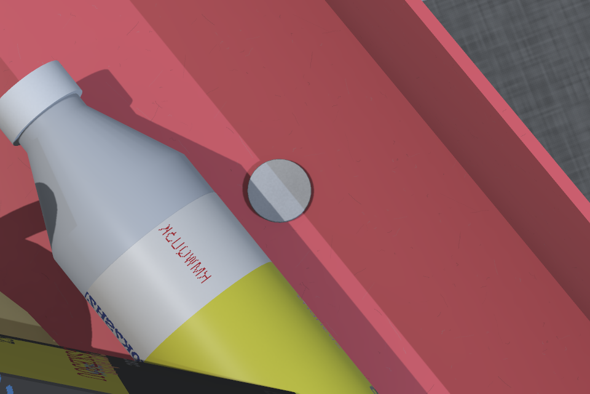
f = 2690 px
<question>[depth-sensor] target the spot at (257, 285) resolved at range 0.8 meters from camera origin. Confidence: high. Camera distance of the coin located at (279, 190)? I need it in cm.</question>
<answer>84.8 centimetres.</answer>
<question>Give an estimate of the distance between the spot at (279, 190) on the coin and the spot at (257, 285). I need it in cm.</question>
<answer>5.6 centimetres.</answer>
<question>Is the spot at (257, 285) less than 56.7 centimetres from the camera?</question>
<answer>No.</answer>
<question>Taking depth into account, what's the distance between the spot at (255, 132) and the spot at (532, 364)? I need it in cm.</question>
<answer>11.4 centimetres.</answer>
